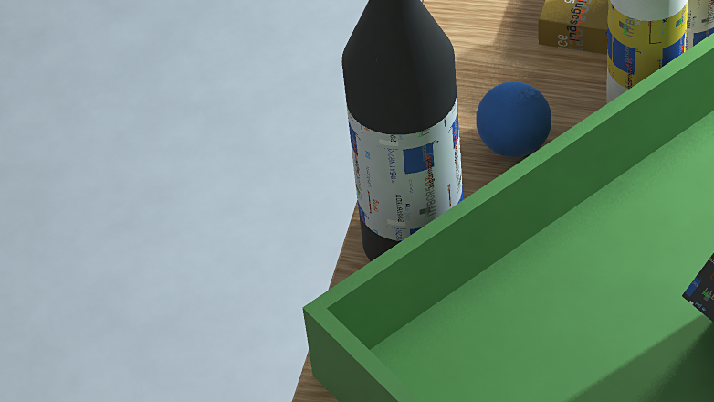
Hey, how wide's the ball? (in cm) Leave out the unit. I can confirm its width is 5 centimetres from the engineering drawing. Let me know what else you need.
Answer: 5
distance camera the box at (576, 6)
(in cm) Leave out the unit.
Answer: 138
